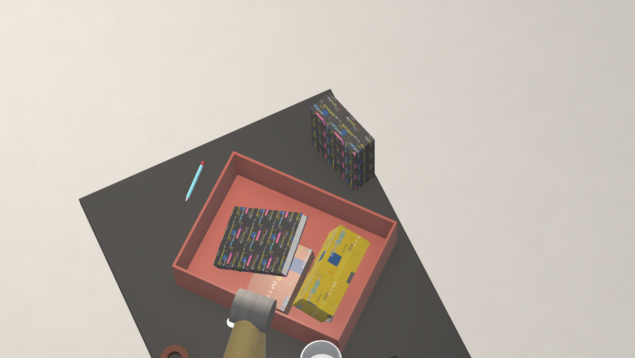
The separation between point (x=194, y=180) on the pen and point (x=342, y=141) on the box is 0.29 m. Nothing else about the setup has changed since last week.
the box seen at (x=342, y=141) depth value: 3.4 m.
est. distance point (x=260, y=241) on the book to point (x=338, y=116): 0.24 m.
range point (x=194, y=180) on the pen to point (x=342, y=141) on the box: 0.29 m.
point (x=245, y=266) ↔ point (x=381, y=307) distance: 0.24 m.
